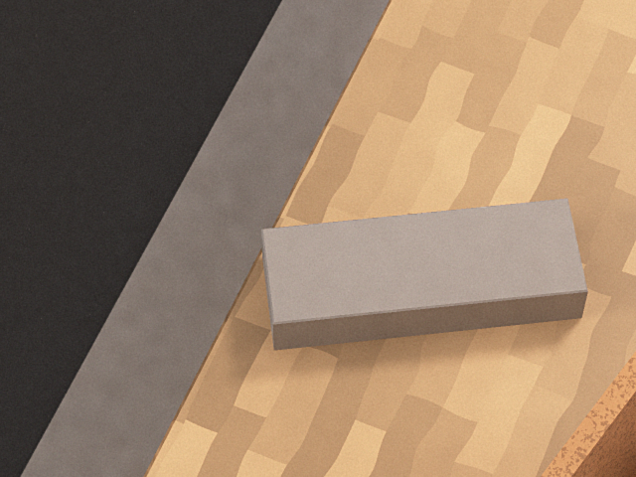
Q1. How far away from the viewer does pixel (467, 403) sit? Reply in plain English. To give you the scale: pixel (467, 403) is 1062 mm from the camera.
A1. Based on your figure, 1062 mm.

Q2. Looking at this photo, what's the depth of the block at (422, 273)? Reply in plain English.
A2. Depth: 1067 mm.

